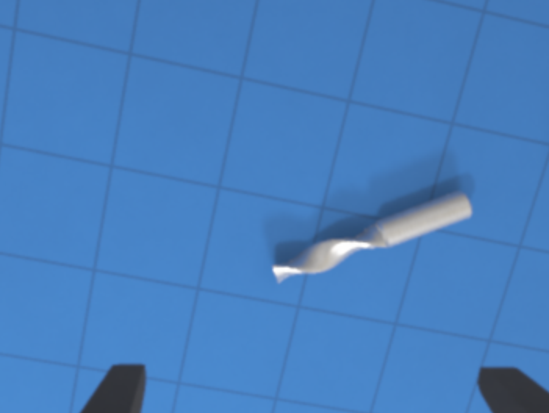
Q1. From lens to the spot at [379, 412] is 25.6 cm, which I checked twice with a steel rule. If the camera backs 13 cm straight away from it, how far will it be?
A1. 38.6 cm

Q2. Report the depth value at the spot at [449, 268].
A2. 24.9 cm

